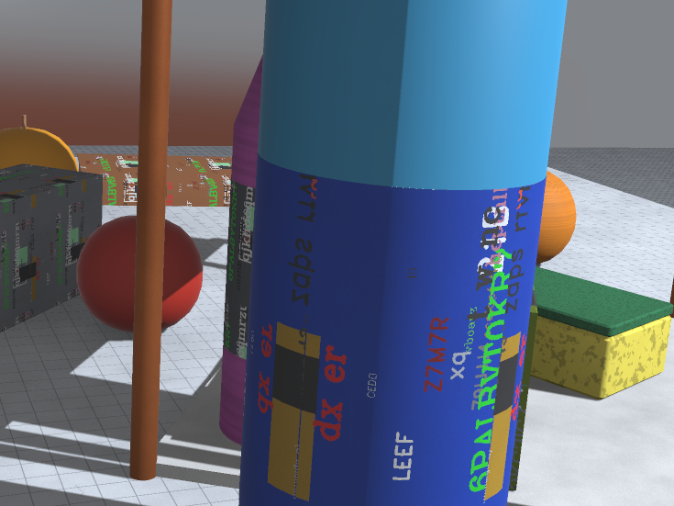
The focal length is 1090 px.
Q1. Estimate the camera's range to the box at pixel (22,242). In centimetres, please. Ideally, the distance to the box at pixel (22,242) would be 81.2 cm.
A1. 61.9

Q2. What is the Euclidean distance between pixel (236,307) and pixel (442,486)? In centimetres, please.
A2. 17.4

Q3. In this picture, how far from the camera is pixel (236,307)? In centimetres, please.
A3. 46.7

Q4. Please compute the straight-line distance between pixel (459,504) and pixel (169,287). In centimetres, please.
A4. 31.2

